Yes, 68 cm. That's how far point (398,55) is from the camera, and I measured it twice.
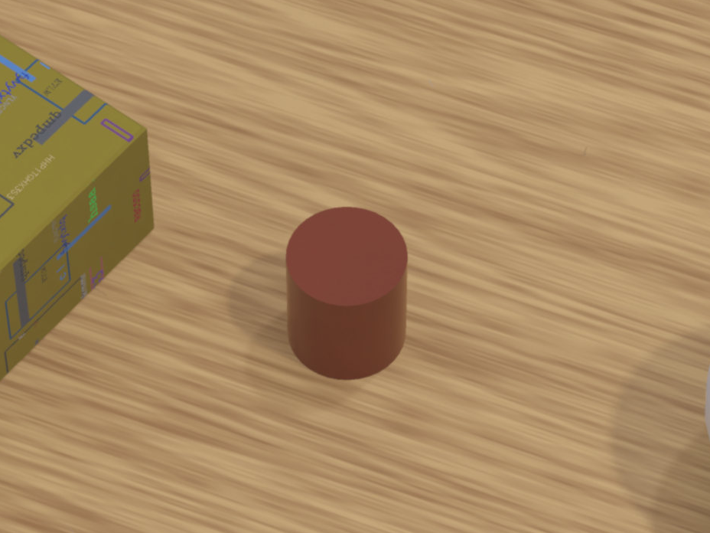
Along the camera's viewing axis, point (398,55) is 68 cm out.
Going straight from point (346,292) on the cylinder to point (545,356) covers 4.2 cm.
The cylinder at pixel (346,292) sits 62.1 cm from the camera.
